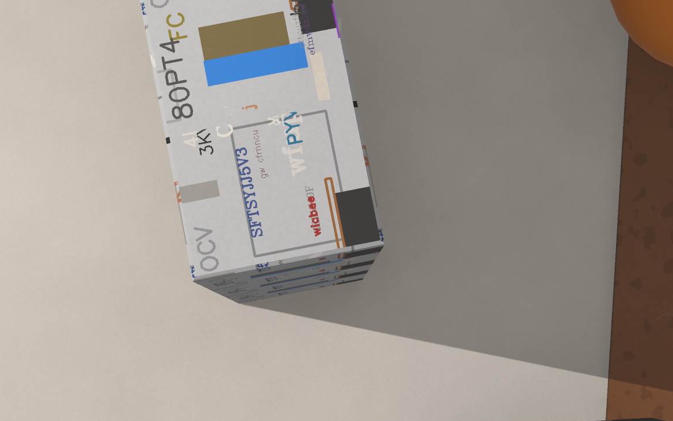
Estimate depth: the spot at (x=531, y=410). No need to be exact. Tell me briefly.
Maybe 47 centimeters.
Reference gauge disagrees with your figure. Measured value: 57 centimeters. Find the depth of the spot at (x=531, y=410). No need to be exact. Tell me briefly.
57 centimeters, as you mentioned.
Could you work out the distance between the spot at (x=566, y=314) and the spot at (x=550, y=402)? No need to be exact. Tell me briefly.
Straight line: 3 centimeters.
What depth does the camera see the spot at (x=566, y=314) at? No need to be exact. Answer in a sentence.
The camera is 57 centimeters from the spot at (x=566, y=314).
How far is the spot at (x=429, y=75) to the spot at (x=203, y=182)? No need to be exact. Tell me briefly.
23 centimeters
